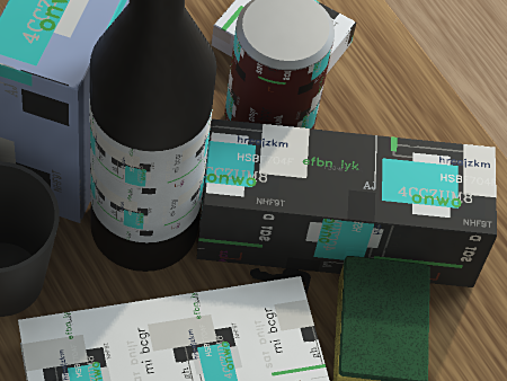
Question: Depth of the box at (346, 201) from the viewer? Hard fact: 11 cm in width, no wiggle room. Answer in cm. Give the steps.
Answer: Physical size ≈ 11.0 cm (your figure)
Endpoints: (345, 257), (357, 133)
Size in pixels = √((357 - 345)² + (257 - 133)²) = 125 px
Focal length ≈ 1490 px
Depth = focal length × physical size / size in pixels = 1490 × 11.0 / 125 = 131.1 cm
